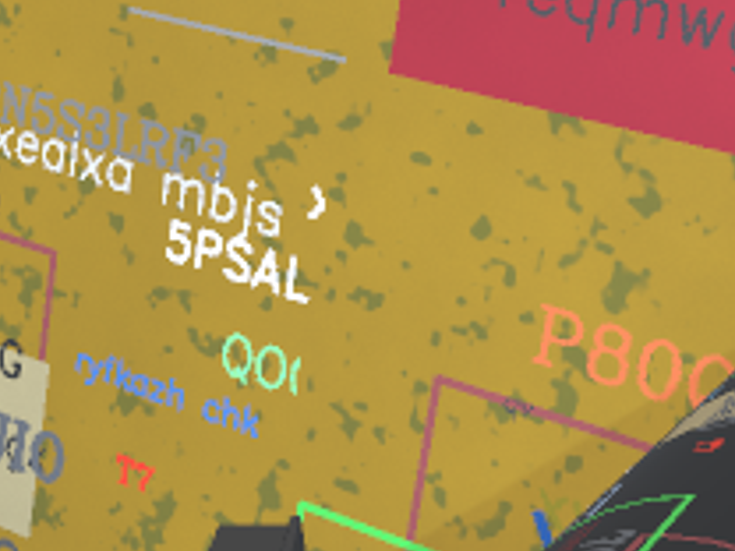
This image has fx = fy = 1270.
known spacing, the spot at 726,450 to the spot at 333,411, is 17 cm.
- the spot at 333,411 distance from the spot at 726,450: 17 cm
